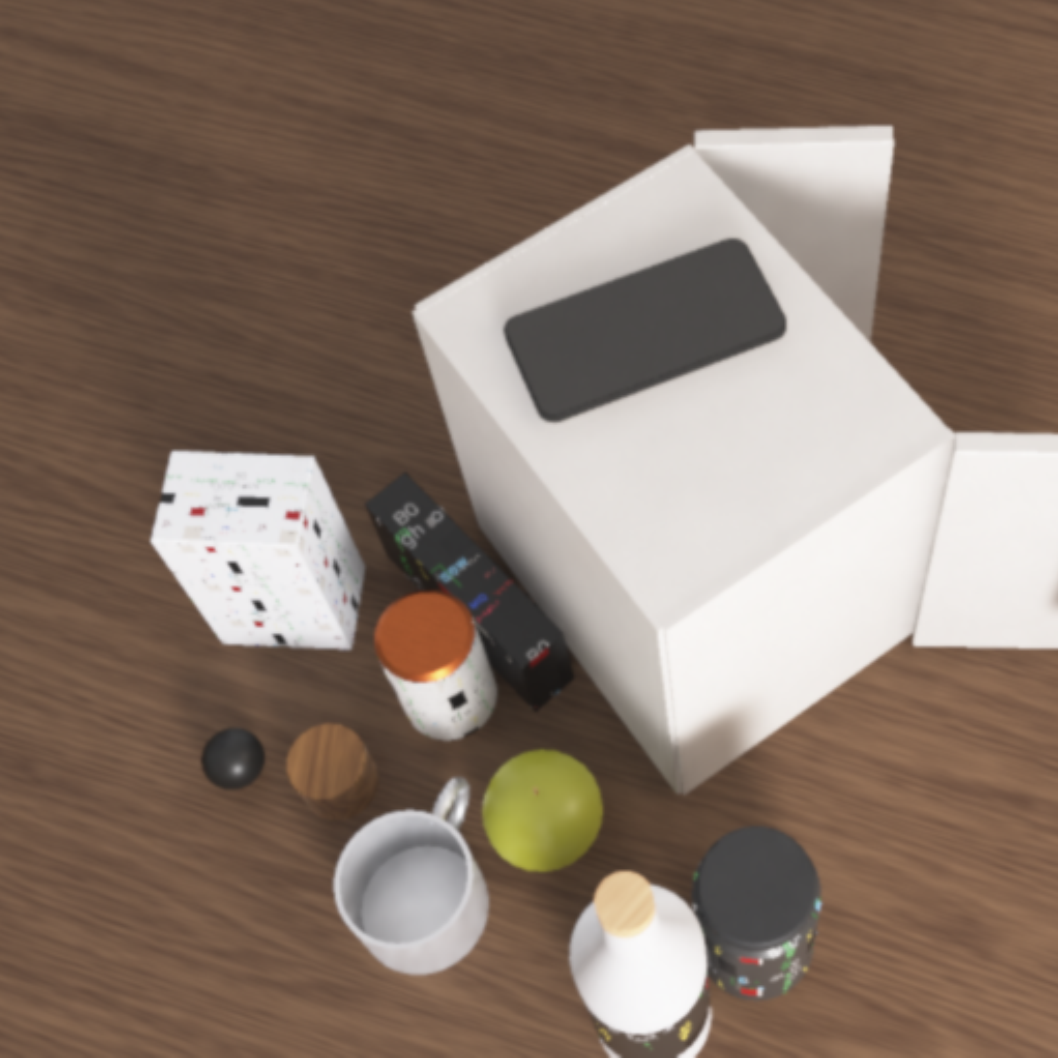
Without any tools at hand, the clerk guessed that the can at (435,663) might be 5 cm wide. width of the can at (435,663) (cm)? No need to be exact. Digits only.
6

